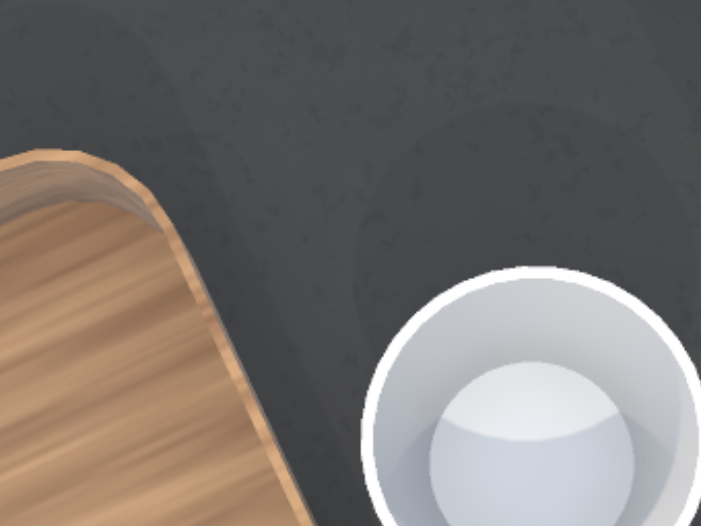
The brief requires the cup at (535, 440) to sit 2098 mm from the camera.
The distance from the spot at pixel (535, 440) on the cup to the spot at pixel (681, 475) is 75 mm.
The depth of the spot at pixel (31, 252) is 1087 mm.
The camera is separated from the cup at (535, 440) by 1075 mm.
